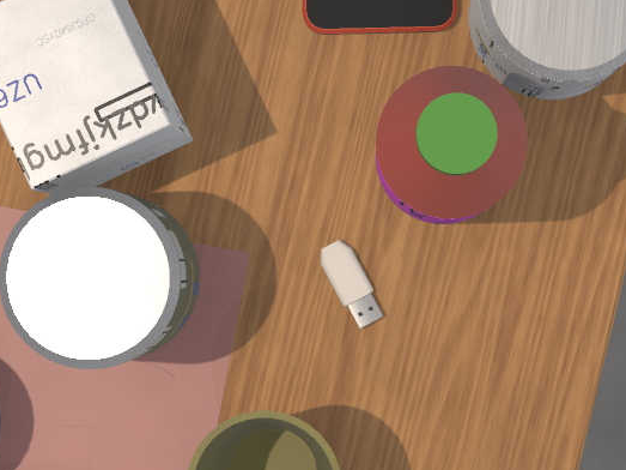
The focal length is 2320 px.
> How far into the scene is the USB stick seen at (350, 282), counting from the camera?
Maybe 41 in.
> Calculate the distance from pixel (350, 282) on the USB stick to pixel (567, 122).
Around 5 in.
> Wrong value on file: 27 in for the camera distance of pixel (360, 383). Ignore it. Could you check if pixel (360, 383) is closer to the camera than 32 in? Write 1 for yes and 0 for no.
0
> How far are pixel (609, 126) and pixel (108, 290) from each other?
Roughly 10 in in a straight line.
